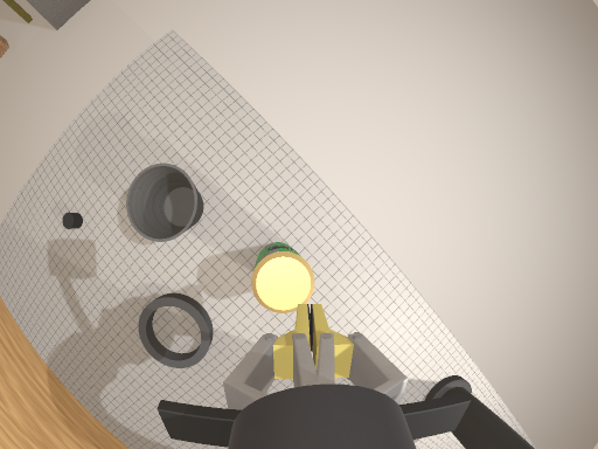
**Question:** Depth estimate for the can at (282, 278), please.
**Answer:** I'd say 23.5 centimeters.

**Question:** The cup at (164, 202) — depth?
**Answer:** It's roughly 34.8 centimeters from the lens.

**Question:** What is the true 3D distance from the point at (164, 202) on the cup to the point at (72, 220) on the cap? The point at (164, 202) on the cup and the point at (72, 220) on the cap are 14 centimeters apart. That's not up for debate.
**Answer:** I get 14 centimeters.

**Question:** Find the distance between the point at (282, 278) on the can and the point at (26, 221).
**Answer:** 43.7 centimeters

